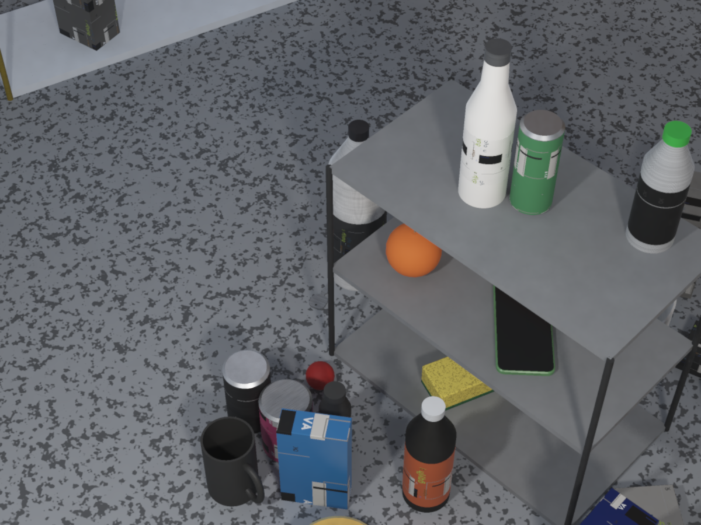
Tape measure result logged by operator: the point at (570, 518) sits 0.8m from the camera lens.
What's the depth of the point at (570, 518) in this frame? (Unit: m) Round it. 0.8
